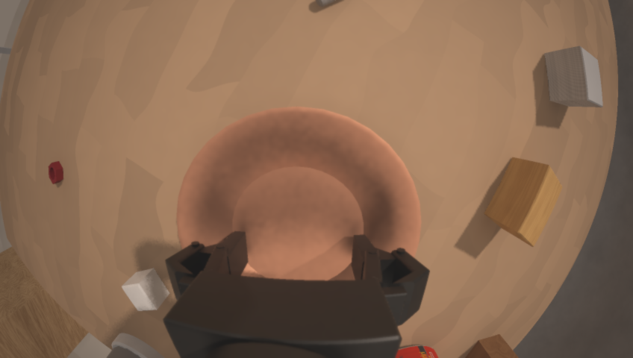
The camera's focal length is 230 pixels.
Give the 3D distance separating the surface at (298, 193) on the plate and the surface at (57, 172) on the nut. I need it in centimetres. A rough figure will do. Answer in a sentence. The distance is about 24 centimeters.
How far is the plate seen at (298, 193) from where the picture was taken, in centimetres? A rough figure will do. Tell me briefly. 14 centimeters or so.
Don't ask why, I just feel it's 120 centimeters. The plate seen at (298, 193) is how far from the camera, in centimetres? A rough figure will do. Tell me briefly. Around 14 centimeters.
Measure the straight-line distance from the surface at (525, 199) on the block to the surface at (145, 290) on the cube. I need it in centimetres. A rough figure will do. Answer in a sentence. It's about 28 centimeters.
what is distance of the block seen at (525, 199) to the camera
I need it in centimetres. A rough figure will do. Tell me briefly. 11 centimeters or so.
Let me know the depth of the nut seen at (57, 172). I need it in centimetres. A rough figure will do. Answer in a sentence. The nut seen at (57, 172) sits about 12 centimeters away.
